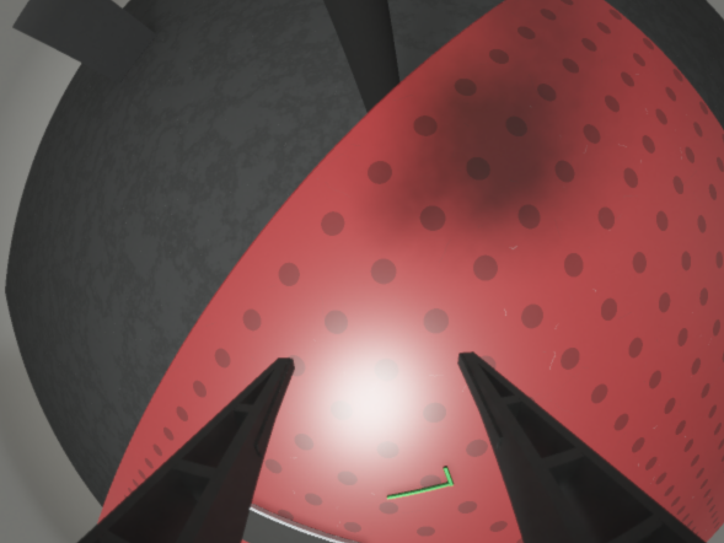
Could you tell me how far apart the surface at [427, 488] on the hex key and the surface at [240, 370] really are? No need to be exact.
6 inches
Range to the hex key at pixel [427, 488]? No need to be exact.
7 inches
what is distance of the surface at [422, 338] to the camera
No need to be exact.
7 inches
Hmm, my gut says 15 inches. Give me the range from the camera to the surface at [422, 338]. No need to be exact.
7 inches
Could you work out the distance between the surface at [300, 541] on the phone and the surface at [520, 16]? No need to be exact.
19 inches
